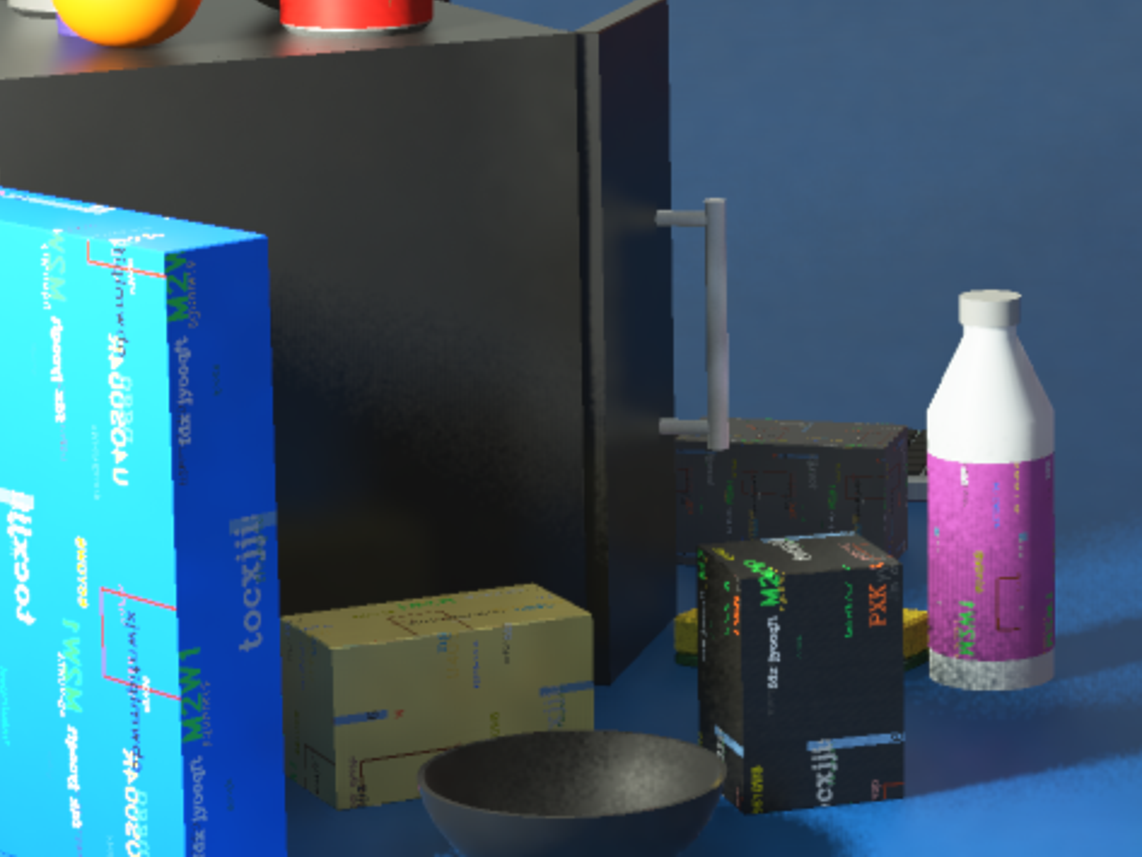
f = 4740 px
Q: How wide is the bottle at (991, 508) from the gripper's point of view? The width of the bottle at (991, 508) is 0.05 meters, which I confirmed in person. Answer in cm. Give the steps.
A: Real size ≈ 5.0 cm (from the question)
So the width is 5.0 cm.
